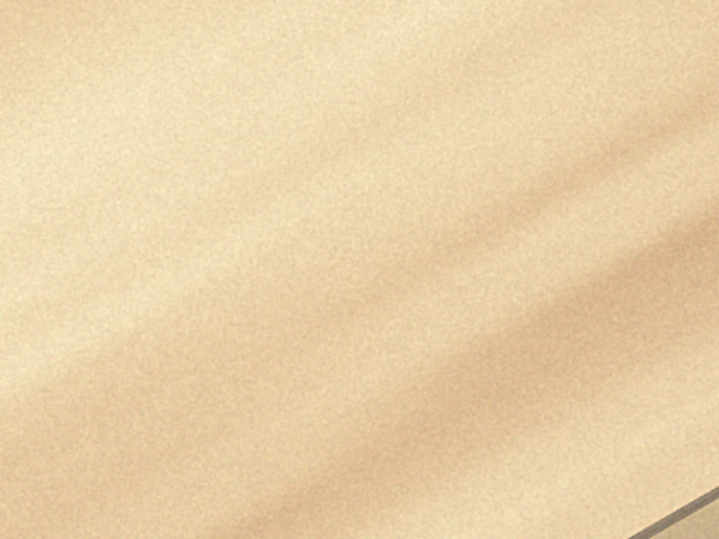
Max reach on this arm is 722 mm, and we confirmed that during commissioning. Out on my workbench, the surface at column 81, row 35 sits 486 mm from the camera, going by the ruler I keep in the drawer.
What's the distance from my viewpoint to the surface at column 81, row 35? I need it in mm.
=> 486 mm
